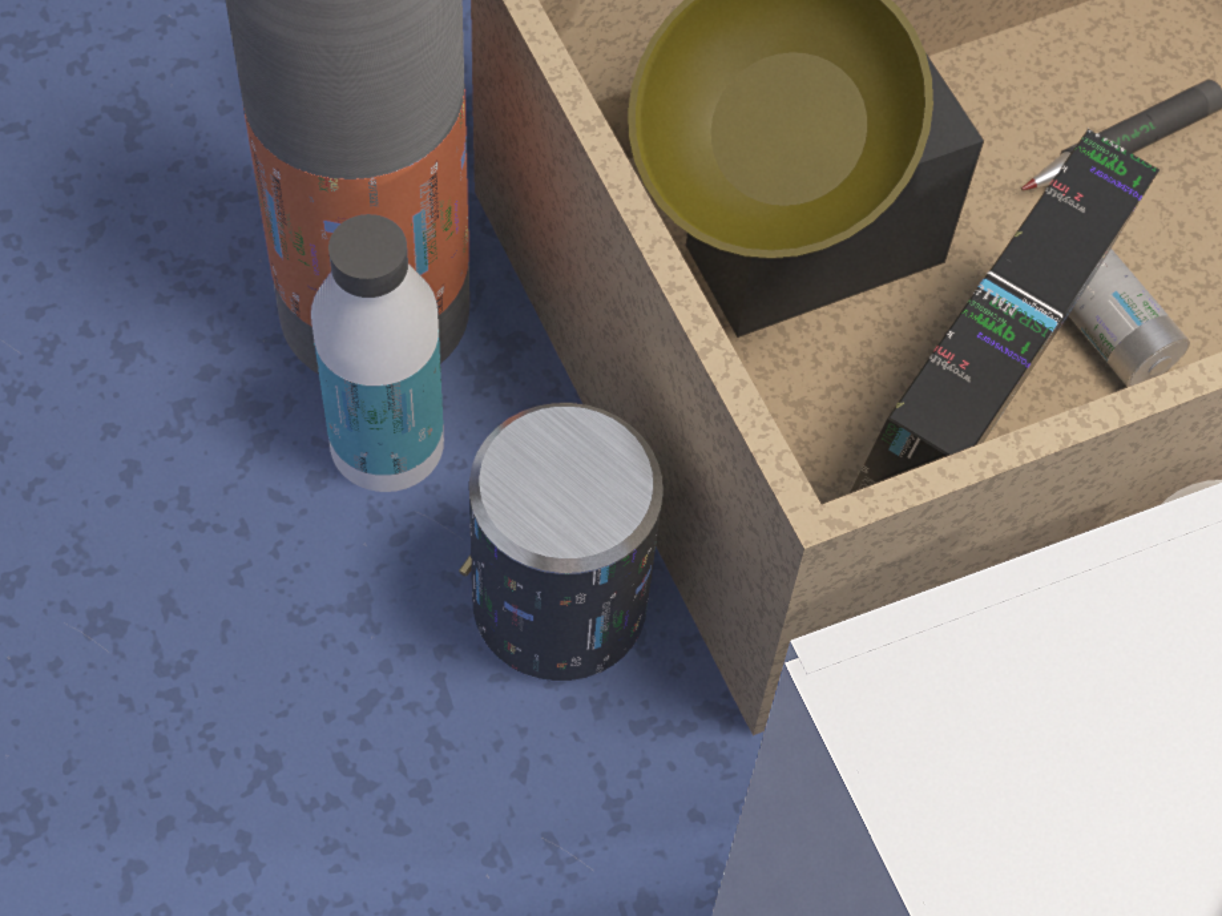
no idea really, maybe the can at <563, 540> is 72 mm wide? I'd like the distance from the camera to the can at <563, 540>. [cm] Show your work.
Real size ~ 7.0 cm
Edges: (471, 542), (654, 542)
Size in pixels = 654 - 471 = 183 px
Focal length ~ 2100 px
Distance = focal length * real size / size in pixels = 2100 * 7.0 / 183 = 80.3 cm
